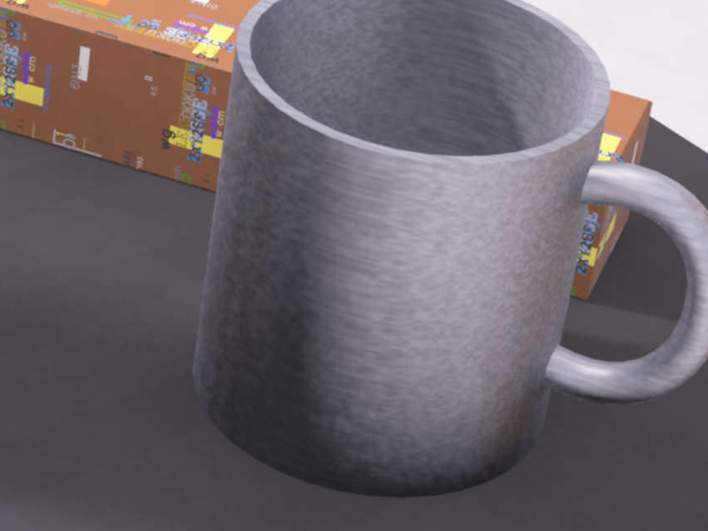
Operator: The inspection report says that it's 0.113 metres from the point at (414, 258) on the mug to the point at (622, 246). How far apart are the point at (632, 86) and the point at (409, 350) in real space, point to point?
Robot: 1.549 metres.
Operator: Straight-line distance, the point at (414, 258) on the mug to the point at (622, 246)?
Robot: 0.113 metres.
